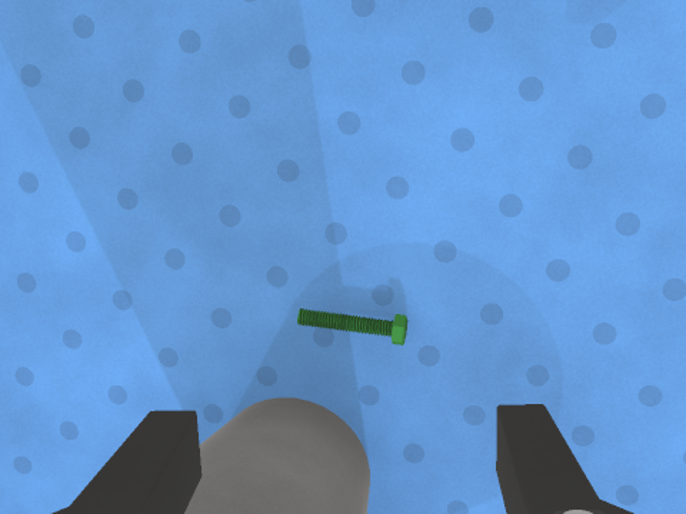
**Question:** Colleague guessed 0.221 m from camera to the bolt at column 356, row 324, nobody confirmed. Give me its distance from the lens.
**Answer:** The camera is separated from the bolt at column 356, row 324 by 0.276 m.

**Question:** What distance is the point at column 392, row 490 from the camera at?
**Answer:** The distance between the lens and the point at column 392, row 490 is 0.295 m.

